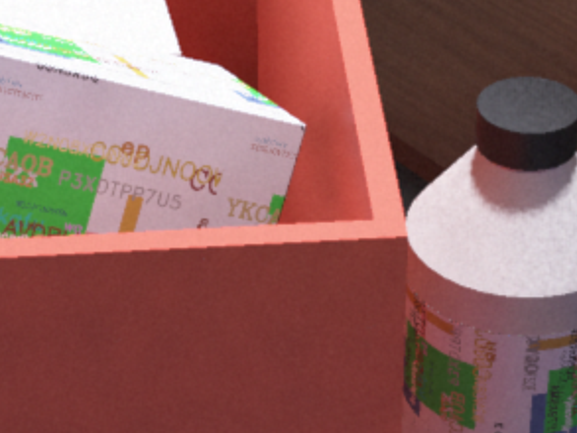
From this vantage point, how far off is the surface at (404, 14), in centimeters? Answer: about 98.1 cm
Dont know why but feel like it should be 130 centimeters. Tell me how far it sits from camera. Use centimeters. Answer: about 98.1 cm
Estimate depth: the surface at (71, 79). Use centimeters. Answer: about 56.8 cm
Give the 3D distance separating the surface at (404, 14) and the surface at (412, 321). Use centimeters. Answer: about 29.5 cm
